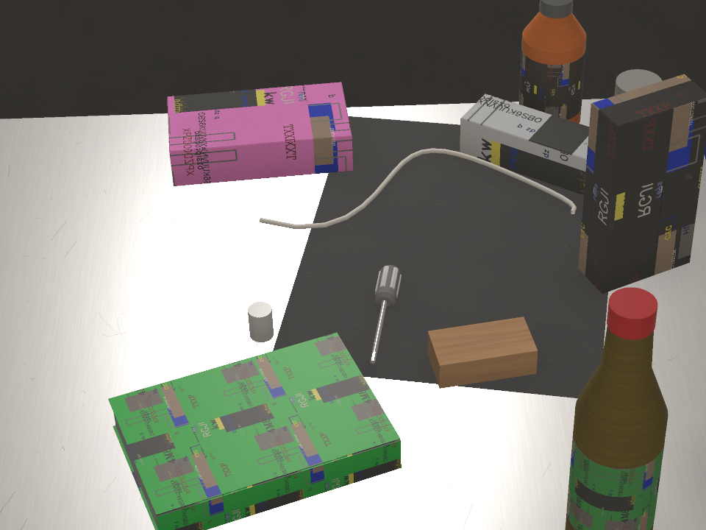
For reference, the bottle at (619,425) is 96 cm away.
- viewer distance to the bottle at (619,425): 96 cm
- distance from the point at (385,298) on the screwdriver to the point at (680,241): 23.4 cm
